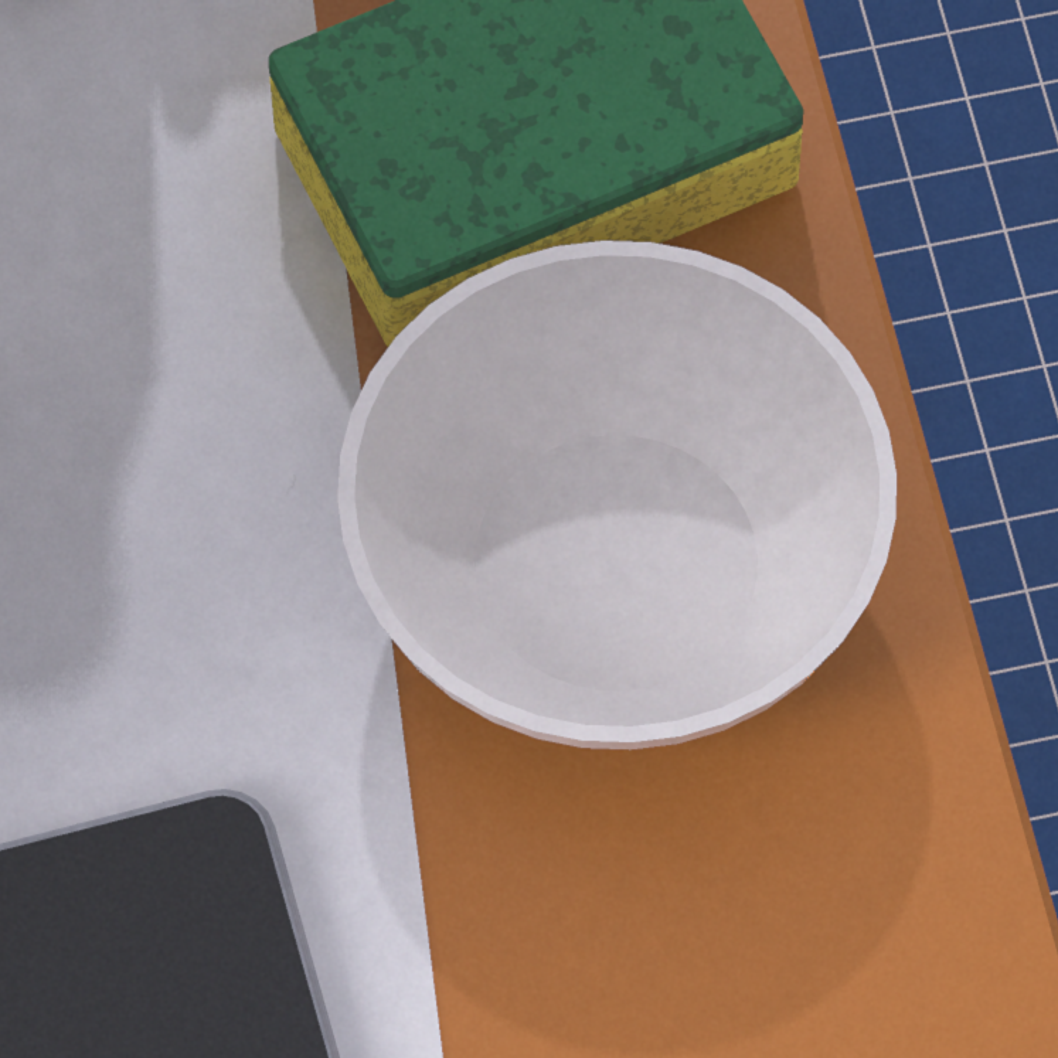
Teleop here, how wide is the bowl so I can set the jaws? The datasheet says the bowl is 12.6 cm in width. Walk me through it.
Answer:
True size ≈ 12.6 cm (from the question)
So the width is 12.6 cm.
